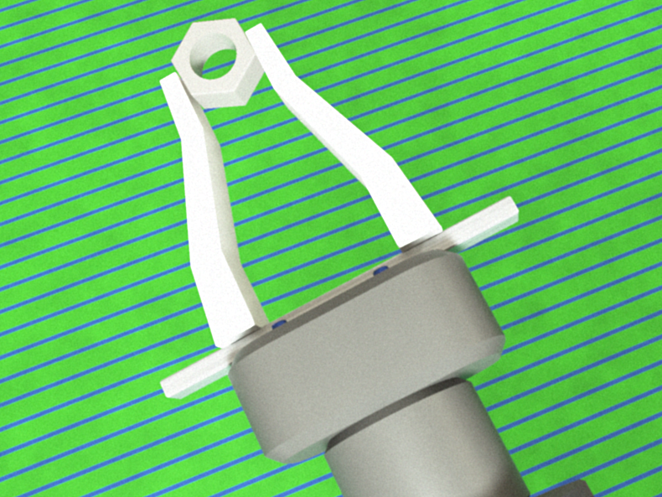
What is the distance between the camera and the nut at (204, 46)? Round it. 13 in.
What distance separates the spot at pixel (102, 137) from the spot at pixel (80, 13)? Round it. 9 in.
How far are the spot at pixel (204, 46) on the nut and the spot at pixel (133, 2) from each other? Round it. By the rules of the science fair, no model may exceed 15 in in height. 48 in.
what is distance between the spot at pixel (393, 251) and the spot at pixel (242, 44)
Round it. 41 in.
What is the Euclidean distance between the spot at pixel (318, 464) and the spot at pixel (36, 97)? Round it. 27 in.
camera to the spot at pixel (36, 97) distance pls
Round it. 55 in.
